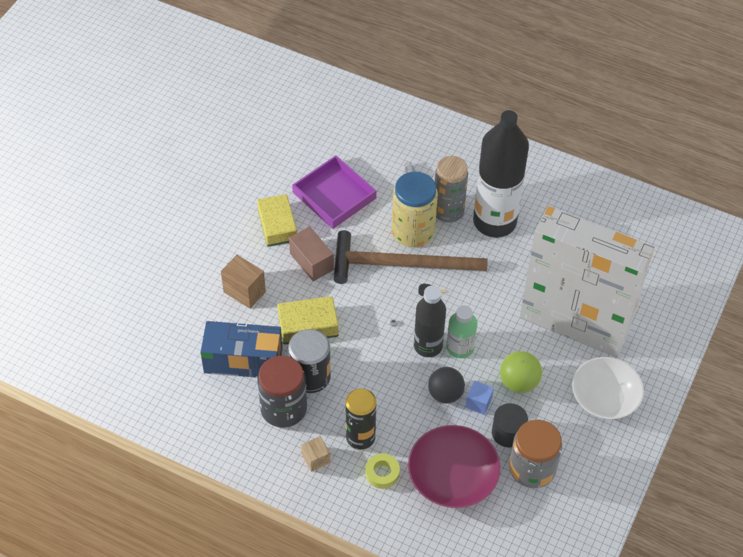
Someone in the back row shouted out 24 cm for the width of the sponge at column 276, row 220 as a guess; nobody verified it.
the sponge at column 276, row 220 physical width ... 6 cm
